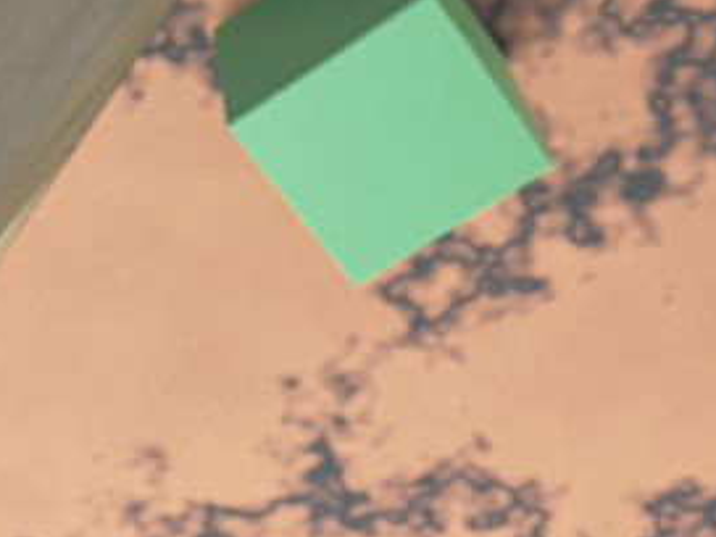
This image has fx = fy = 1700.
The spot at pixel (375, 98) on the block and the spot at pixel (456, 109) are 1.2 cm apart.
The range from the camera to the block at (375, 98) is 24.5 cm.
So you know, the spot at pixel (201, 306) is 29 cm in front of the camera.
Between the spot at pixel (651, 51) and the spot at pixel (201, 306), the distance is 8.4 cm.
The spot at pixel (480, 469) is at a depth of 31.7 cm.
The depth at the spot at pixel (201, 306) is 29 cm.
